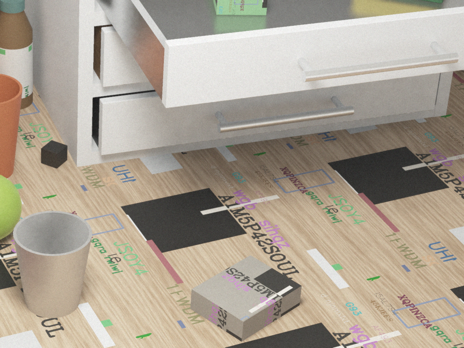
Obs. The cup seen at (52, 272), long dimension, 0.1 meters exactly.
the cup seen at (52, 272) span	0.1 meters
